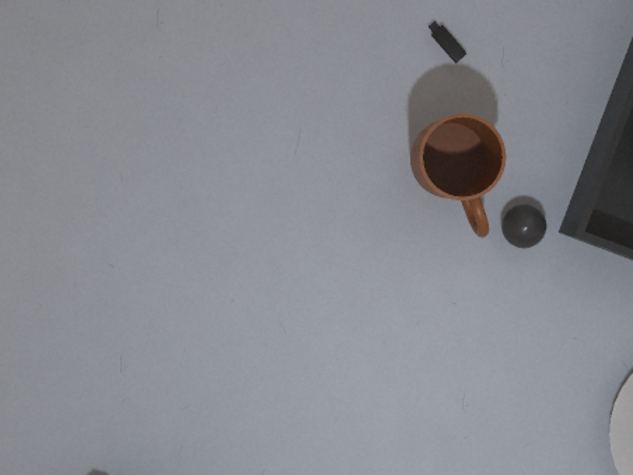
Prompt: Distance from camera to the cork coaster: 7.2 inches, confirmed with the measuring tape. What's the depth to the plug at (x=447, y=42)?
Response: around 45.7 inches

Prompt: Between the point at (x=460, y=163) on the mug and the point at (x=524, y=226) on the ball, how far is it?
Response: around 3.3 inches

